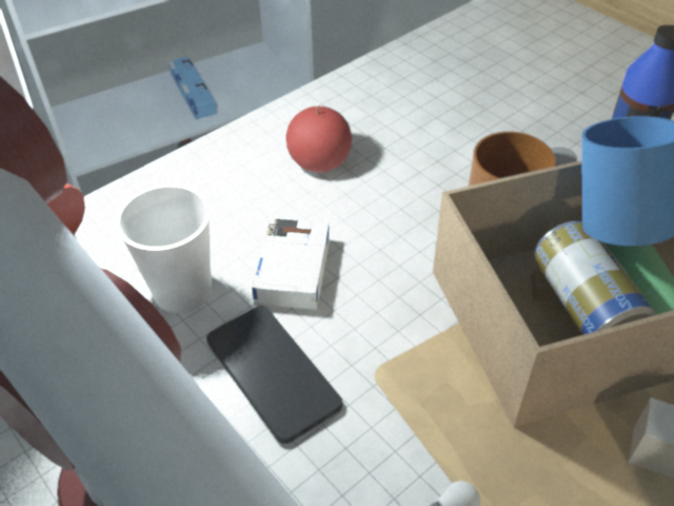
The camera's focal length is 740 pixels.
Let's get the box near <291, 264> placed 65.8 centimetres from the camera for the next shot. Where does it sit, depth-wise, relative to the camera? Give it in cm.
79.4 centimetres
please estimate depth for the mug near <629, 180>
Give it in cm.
66 centimetres
